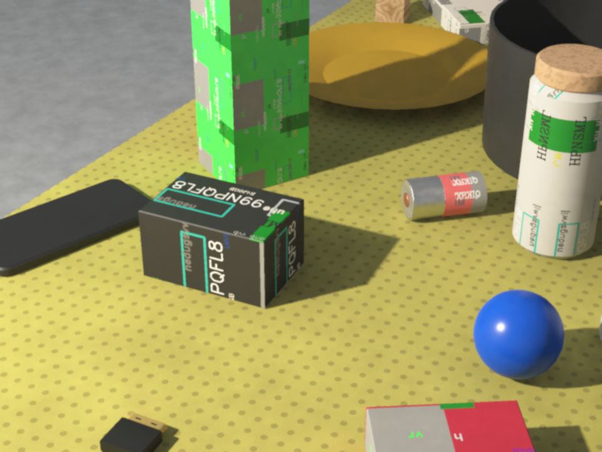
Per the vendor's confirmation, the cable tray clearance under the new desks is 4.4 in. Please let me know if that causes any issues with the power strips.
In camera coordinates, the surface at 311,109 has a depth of 41.4 in.
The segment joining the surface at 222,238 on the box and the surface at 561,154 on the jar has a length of 9.7 in.
